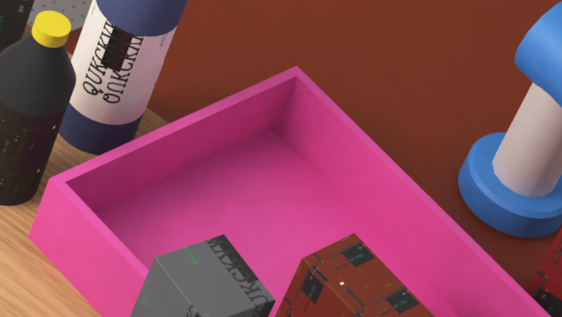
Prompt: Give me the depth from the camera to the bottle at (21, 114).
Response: about 236 cm

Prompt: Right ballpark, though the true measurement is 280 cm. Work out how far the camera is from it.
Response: 280 cm

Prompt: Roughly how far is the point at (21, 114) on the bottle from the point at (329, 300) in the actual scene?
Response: about 35 cm

